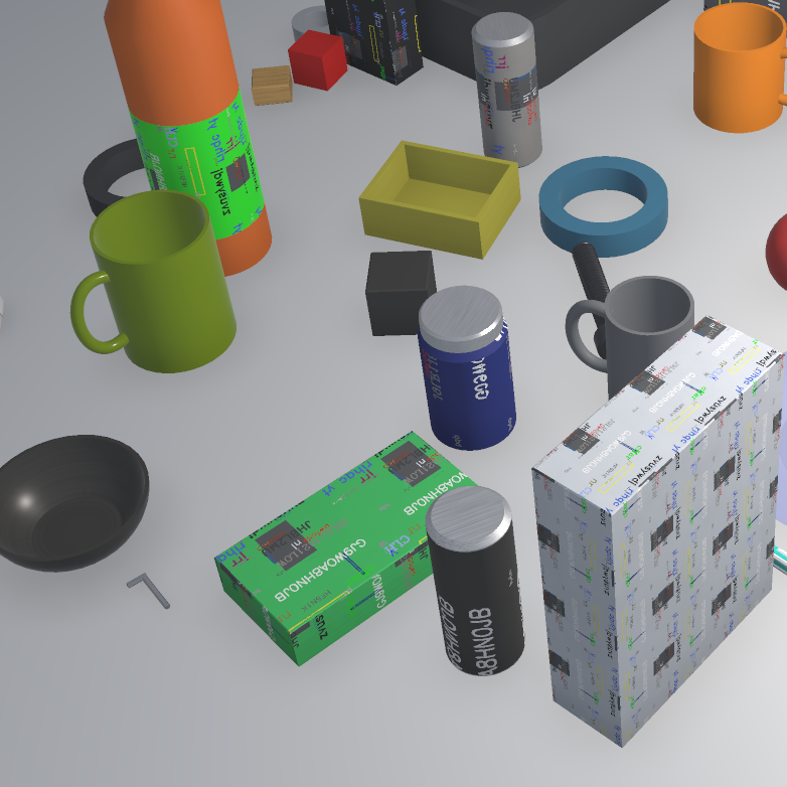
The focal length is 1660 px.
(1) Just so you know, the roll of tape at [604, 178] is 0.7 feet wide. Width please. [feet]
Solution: 0.7 feet
